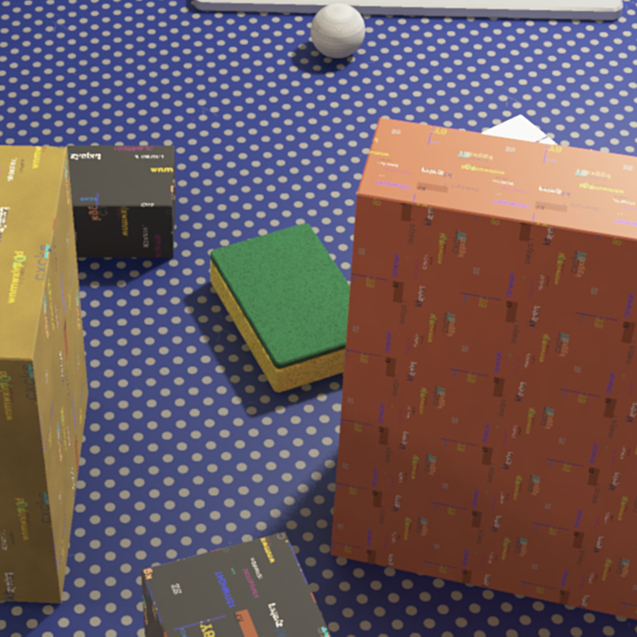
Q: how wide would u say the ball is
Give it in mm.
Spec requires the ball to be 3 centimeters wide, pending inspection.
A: around 40 mm
